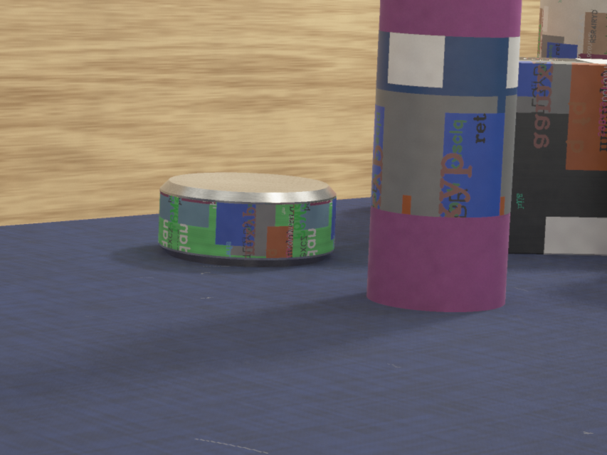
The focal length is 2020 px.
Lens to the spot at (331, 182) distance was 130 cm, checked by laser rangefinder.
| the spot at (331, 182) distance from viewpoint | 130 cm |
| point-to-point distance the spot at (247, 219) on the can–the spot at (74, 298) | 9.5 cm |
